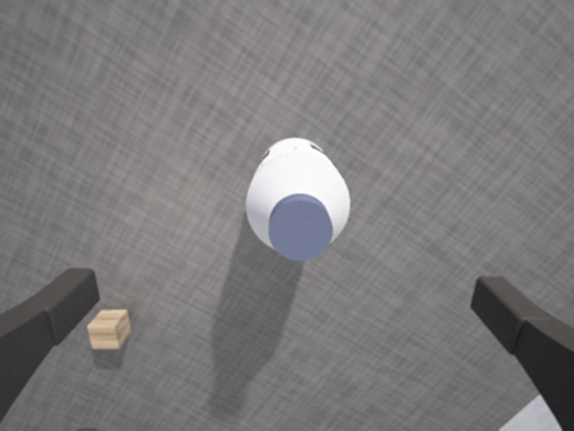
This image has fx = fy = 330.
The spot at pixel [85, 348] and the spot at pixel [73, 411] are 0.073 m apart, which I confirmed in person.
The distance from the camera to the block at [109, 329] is 0.247 m.
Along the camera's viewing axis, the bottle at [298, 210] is 0.129 m out.
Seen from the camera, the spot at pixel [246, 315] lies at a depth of 0.268 m.
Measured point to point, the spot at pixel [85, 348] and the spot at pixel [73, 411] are 0.073 m apart.
